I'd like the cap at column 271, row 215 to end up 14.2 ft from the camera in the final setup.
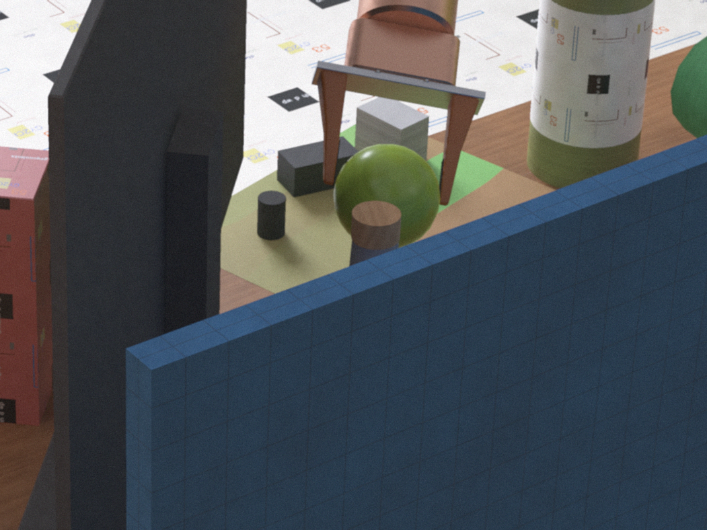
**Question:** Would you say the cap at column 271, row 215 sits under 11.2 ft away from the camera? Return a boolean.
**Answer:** true

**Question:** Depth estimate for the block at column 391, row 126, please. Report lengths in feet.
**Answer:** ~7.2 ft

